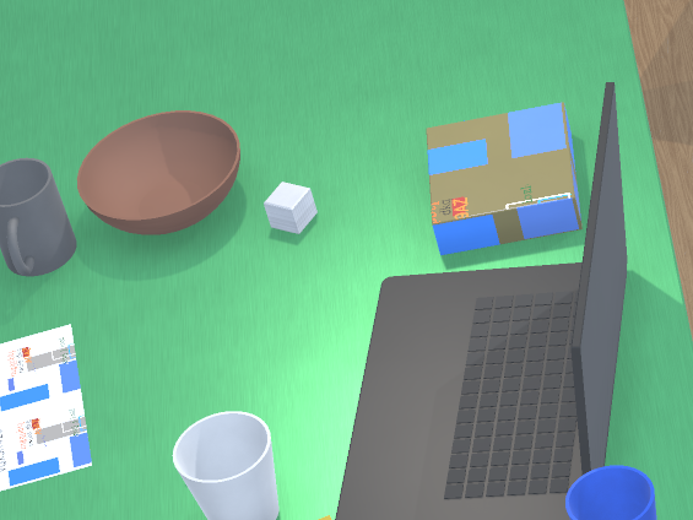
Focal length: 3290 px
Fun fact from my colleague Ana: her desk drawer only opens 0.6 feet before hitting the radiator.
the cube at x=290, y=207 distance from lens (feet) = 10.6
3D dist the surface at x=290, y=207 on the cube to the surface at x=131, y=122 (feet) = 0.7
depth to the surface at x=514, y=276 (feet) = 10.2
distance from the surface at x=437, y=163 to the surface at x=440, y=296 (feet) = 0.5
